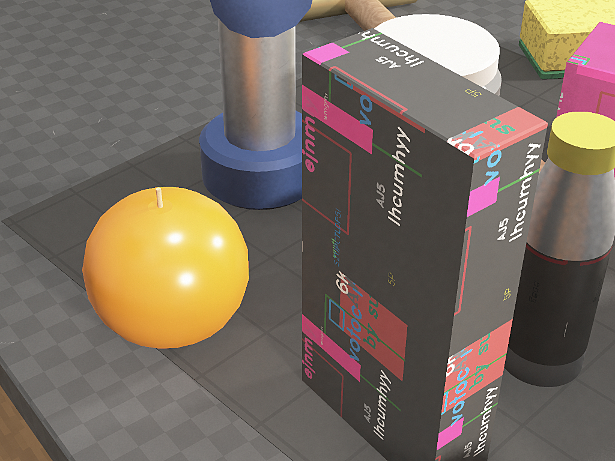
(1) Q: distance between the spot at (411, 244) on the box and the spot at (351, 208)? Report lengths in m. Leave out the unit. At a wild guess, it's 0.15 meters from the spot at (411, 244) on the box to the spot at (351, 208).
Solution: 0.034
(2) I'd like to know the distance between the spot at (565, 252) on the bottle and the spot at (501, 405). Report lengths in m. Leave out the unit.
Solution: 0.088
